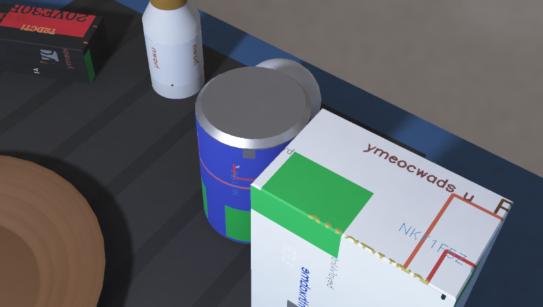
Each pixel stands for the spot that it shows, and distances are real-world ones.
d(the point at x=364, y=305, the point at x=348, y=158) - 7 cm
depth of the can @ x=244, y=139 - 40 cm
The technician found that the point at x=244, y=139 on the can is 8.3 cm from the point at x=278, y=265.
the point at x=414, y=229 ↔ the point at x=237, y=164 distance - 13.7 cm
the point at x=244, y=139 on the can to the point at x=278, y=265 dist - 8.3 cm
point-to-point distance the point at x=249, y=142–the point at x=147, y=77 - 21.2 cm
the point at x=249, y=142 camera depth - 37.2 cm
